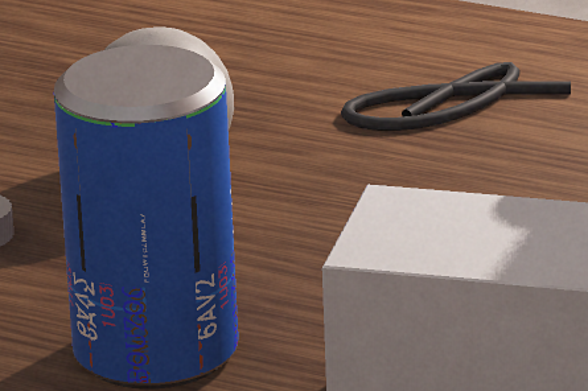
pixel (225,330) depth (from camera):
1.32 m
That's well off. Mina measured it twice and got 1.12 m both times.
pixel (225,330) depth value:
1.12 m
